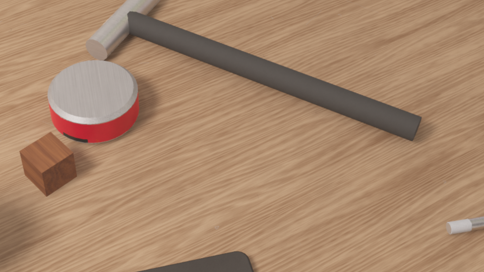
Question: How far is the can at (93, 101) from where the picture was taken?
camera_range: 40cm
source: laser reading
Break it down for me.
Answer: Depth ≈ 40.0 cm (from the question)
There's nothing to calculate: the depth is 40.0 cm.
